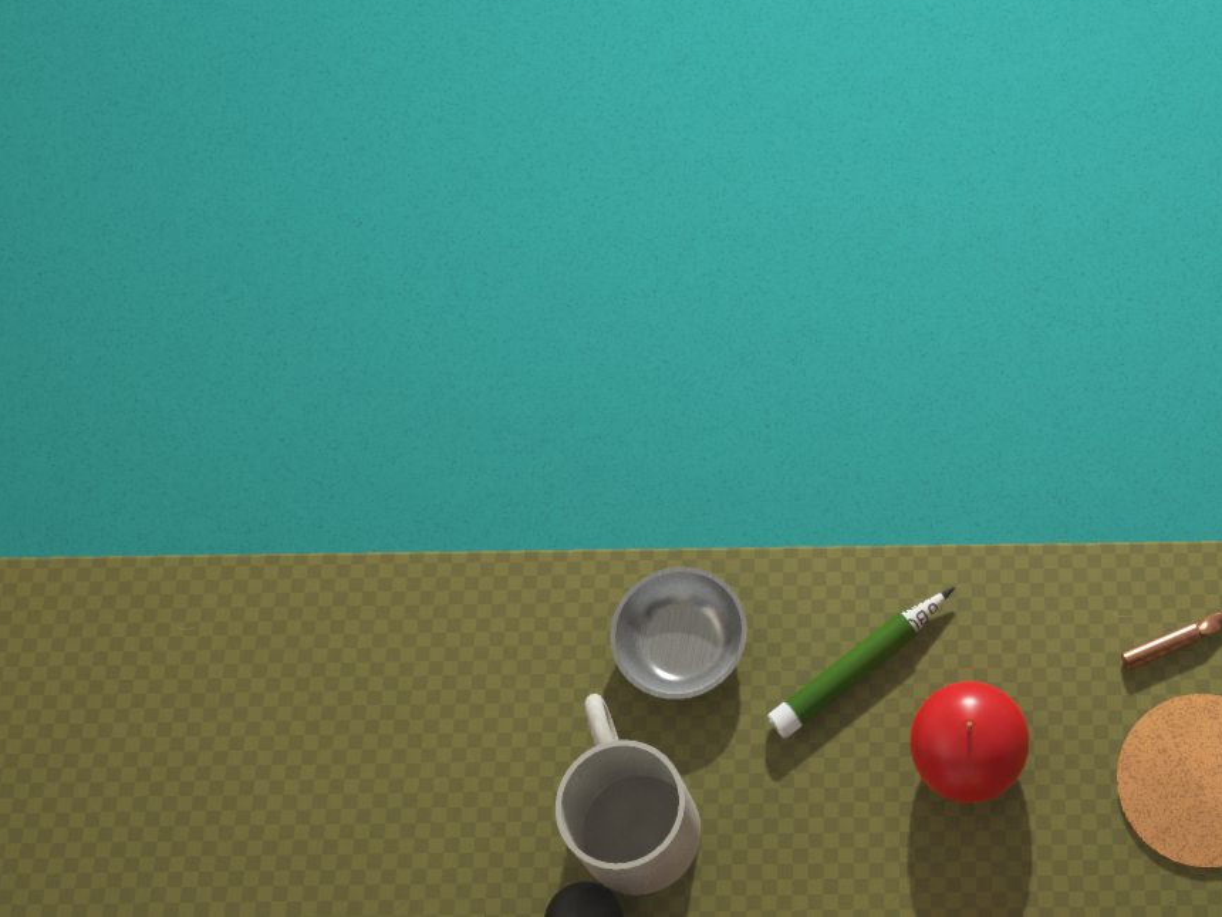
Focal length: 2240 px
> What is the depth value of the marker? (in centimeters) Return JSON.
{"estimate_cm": 126}
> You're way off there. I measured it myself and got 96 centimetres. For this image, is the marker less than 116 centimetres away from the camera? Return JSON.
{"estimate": true}
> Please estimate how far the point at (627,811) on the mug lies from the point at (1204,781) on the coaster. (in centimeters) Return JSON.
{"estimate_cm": 24}
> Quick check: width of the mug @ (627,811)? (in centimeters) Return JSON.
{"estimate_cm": 6}
